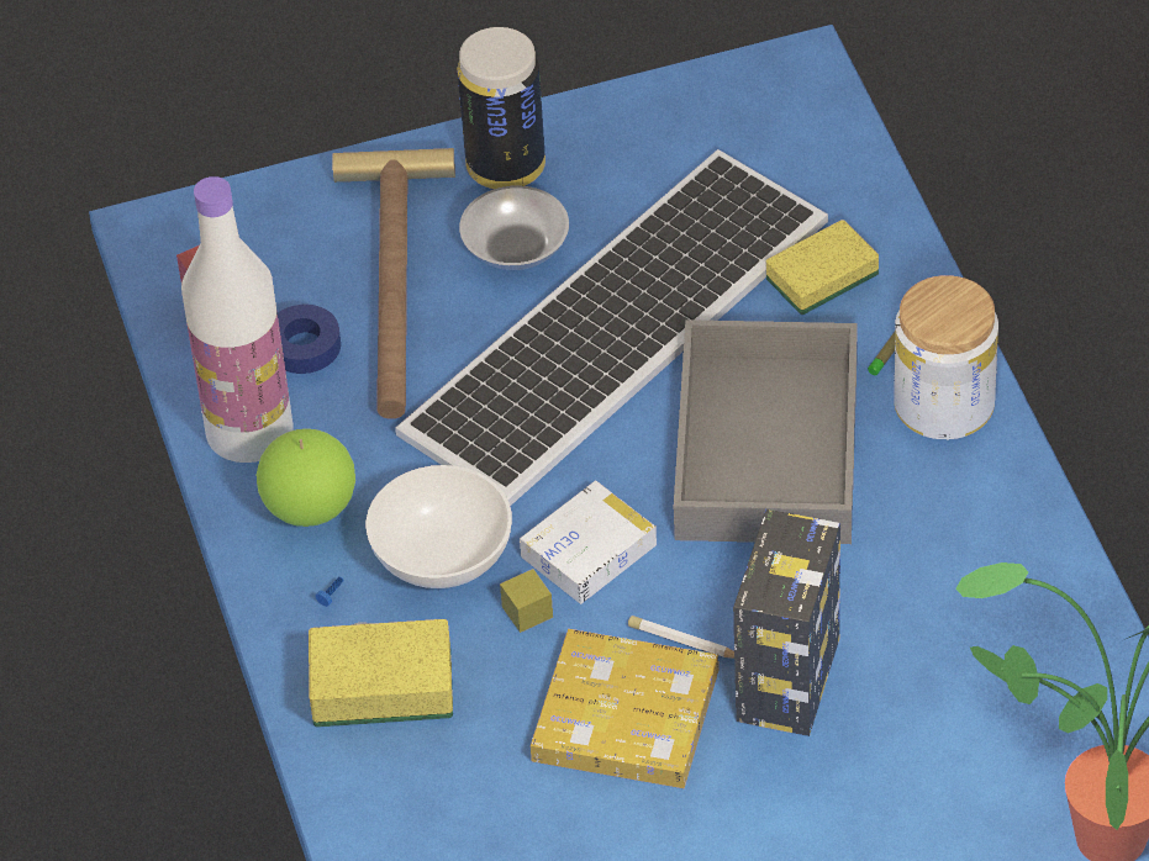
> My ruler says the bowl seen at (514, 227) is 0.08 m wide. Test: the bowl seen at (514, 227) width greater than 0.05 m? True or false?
true
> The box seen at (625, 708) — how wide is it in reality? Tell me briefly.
0.11 m wide.
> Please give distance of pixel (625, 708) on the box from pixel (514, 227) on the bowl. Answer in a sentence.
I get 0.47 m.
